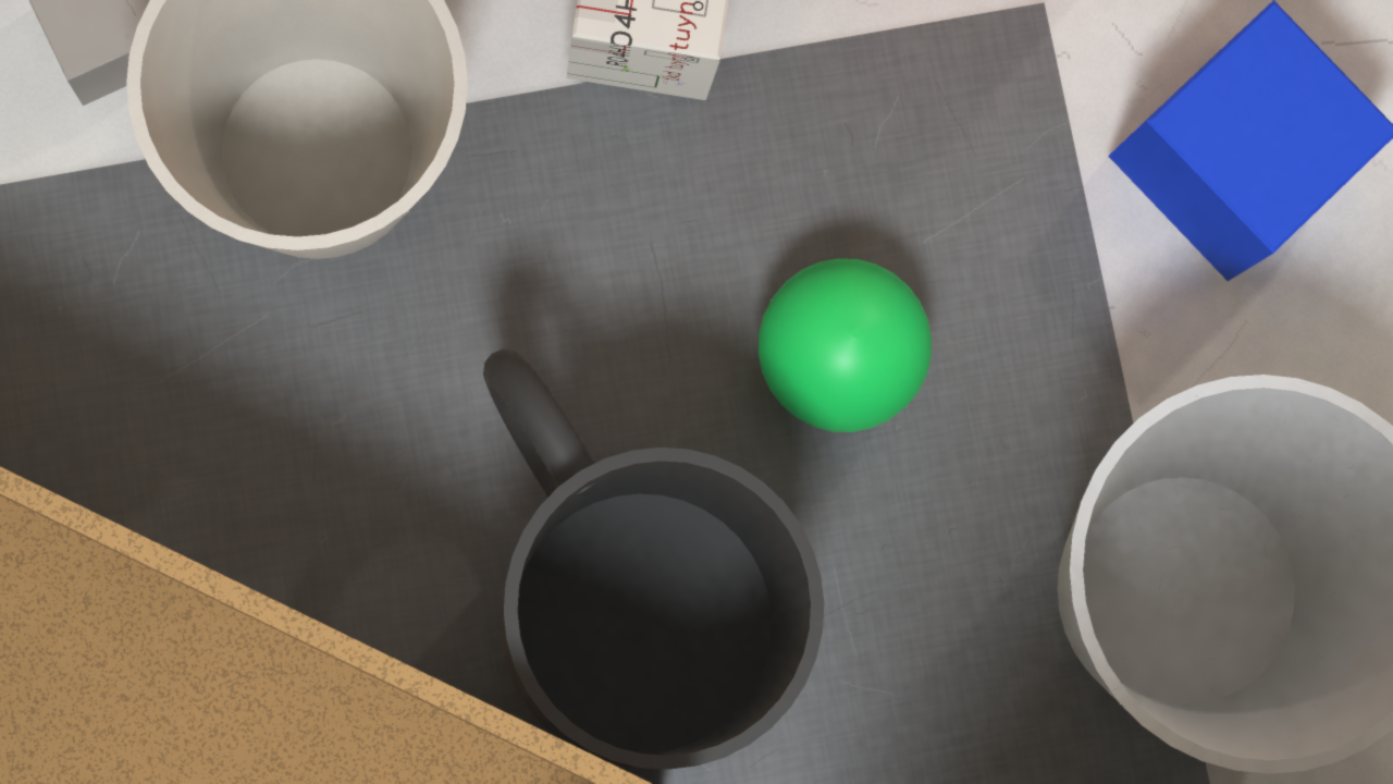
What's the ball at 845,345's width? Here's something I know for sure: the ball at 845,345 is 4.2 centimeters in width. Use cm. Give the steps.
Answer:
True size = 4.2 cm (your figure)
No estimate is needed, so the answer is 4.2 cm.
